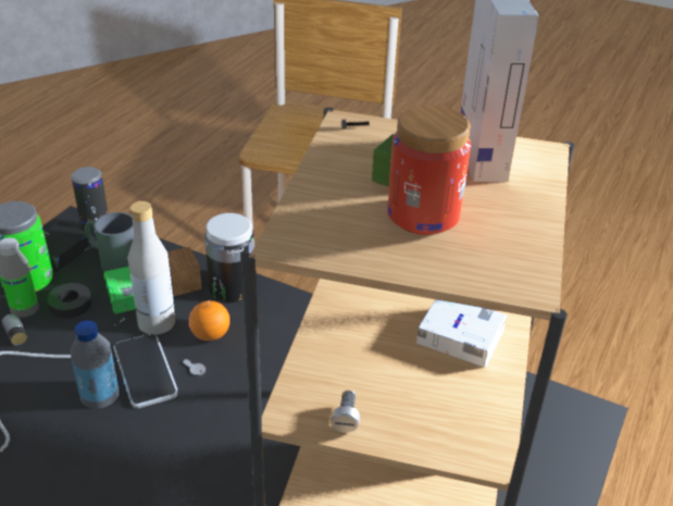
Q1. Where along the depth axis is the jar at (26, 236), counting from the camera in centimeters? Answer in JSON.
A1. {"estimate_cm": 136.5}

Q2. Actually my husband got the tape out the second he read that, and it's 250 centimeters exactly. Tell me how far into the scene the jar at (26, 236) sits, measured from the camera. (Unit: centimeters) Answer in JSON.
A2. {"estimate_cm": 250}

